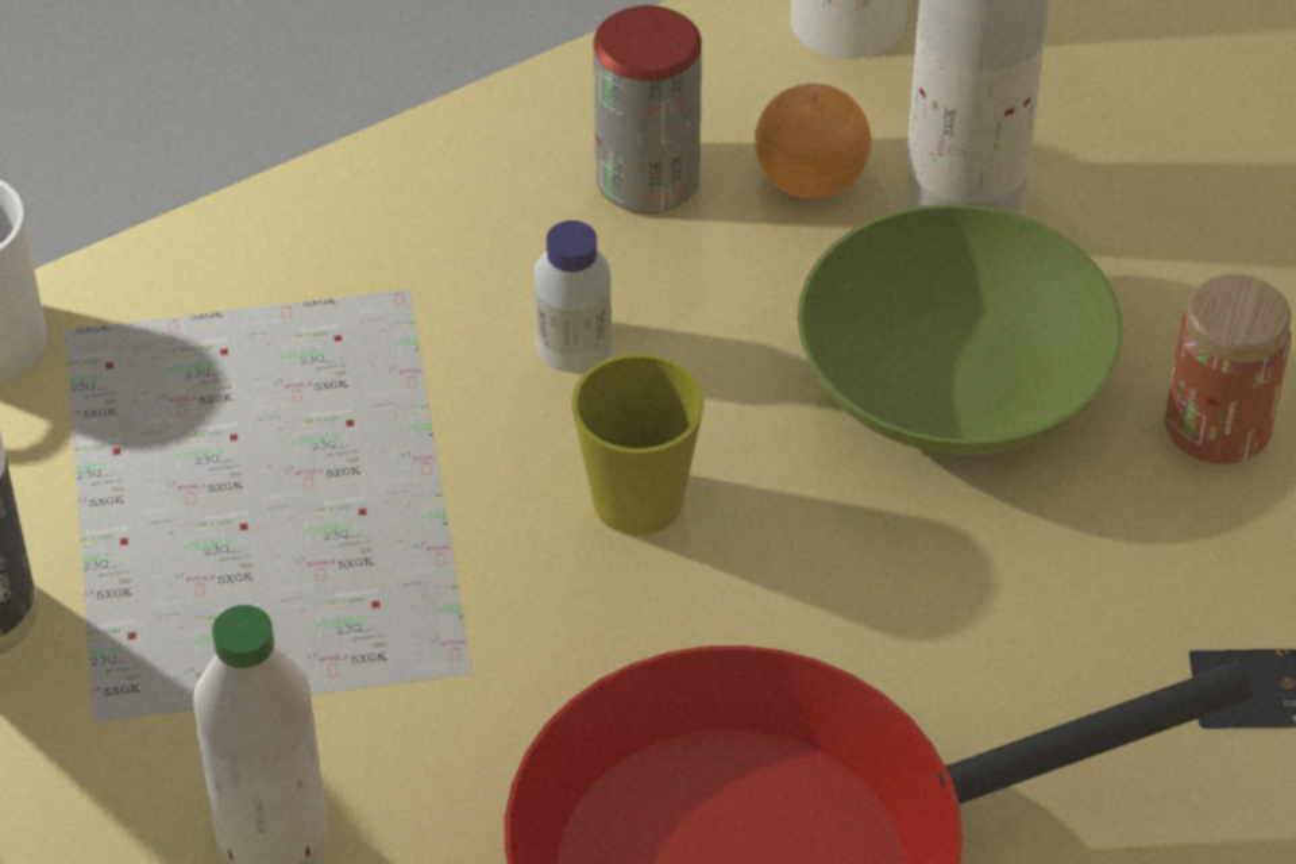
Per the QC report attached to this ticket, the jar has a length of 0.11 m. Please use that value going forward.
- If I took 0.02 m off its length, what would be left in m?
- Going by the figure you gave, it's 0.09 m.
